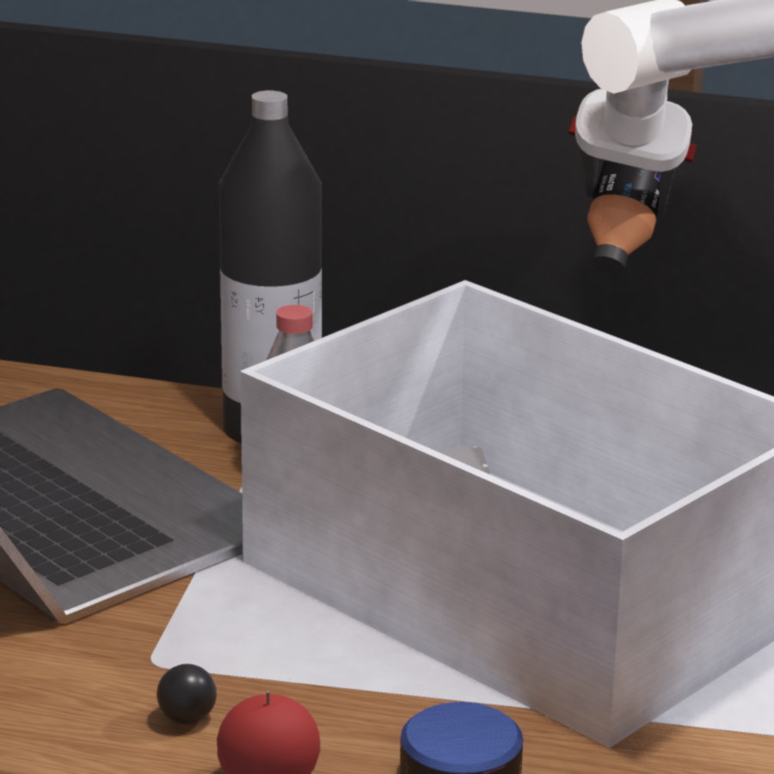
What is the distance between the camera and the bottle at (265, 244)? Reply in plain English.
2 metres from the camera.

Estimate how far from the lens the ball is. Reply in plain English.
That's 1.66 metres.

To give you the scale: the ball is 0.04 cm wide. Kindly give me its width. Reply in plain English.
That 0.04 cm doesn't fit this picture. I'd estimate 0.04 metres.

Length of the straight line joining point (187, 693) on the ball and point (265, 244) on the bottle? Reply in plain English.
~0.48 metres

